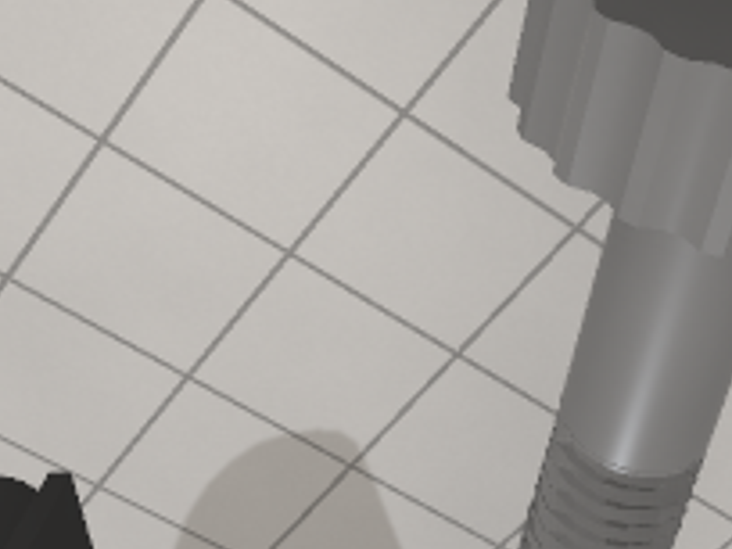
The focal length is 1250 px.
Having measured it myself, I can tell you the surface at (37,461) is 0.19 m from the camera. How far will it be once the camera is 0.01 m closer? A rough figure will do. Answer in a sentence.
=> Going by the figure you gave, it's 0.18 m.
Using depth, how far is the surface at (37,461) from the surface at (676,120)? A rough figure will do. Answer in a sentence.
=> It comes to 0.12 m.
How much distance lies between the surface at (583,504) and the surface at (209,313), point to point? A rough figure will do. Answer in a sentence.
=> It comes to 0.06 m.
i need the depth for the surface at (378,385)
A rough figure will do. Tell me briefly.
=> 0.17 m.
